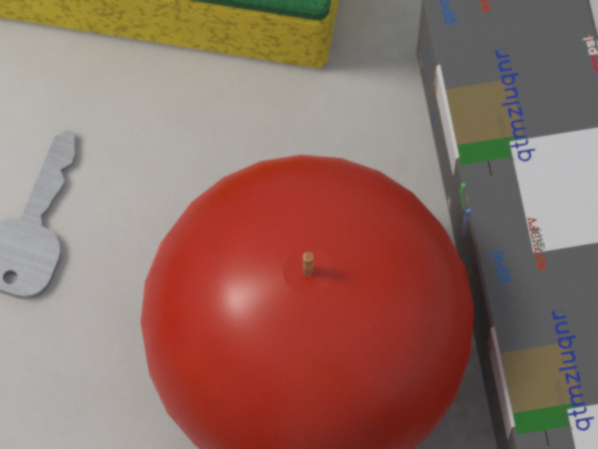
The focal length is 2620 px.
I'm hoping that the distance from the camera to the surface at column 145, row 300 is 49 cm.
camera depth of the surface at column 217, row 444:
64 cm
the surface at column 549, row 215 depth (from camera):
67 cm
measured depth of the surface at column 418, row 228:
63.9 cm
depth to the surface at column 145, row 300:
65.1 cm
